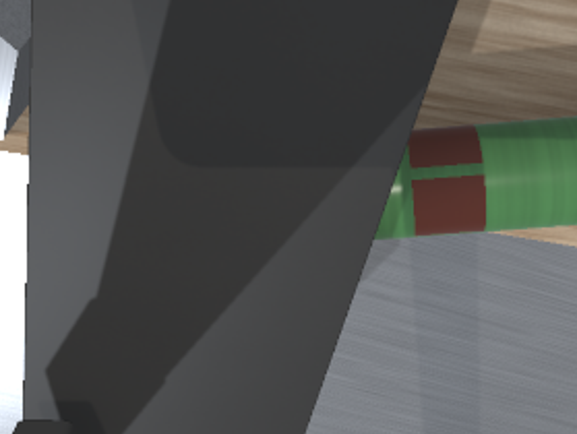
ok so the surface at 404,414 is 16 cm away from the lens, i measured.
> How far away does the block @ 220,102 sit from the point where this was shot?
about 7.2 cm
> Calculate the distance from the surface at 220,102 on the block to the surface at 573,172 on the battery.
about 5.4 cm
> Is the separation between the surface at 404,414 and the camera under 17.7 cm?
yes
